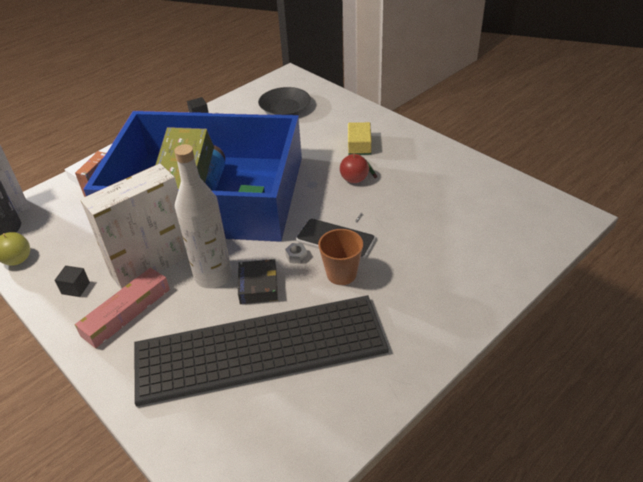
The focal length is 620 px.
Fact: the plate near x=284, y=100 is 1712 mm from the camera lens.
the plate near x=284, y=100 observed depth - 1712 mm
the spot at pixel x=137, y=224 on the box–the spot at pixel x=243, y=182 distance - 353 mm
